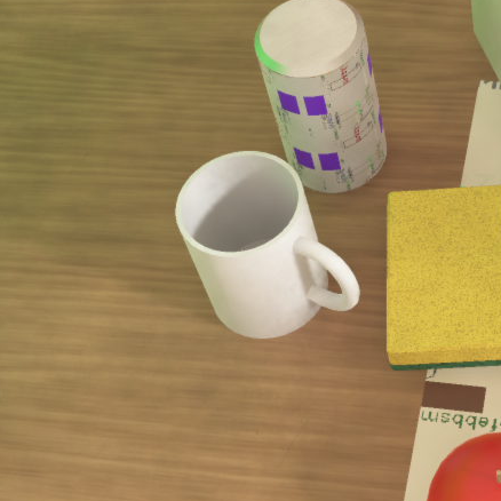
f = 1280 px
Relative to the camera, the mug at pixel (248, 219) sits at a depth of 797 mm.
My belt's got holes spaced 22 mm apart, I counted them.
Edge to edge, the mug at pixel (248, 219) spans 70 mm.
